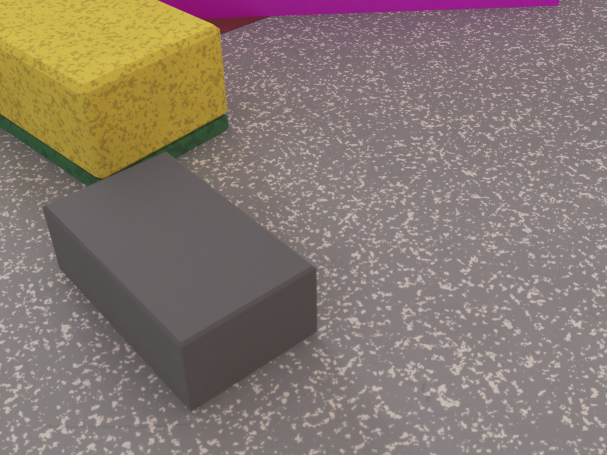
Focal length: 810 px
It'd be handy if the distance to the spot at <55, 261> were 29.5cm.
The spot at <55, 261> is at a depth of 23.7cm.
